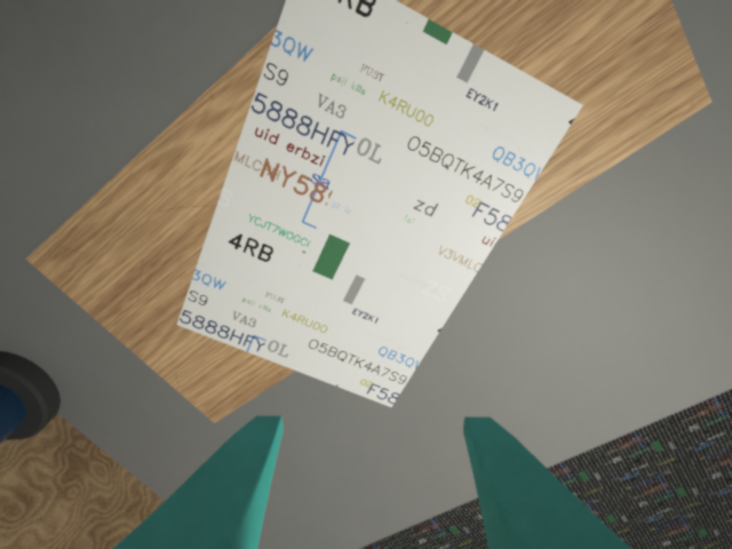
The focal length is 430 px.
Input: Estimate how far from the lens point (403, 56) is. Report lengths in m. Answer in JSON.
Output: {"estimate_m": 0.286}
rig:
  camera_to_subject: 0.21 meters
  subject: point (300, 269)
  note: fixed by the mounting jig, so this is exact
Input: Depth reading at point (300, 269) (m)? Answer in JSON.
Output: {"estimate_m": 0.21}
